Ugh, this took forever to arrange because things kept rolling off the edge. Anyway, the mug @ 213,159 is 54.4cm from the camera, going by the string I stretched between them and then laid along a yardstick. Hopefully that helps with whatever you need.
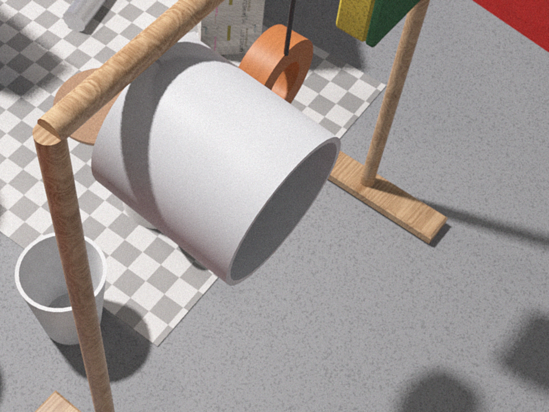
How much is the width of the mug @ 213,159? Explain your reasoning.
Depth ≈ 54.4 cm (given)
Edges: (157, 228), (263, 86)
Size in pixels = √((263 − 157)² + (228 − 86)²) = 177 px
Focal length ≈ 920 px
True size = depth × size in pixels / focal length = 54.4 × 177 / 920 = 10.5 cm
